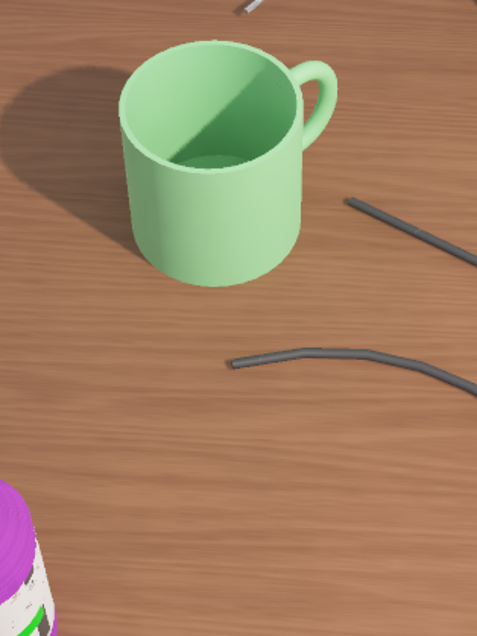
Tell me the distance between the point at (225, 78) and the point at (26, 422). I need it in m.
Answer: 0.202 meters
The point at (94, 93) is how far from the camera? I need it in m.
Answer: 0.818 meters
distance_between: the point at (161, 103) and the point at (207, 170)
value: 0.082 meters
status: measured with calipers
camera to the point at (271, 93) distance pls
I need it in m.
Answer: 0.691 meters
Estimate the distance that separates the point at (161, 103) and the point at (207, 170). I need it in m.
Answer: 0.082 meters
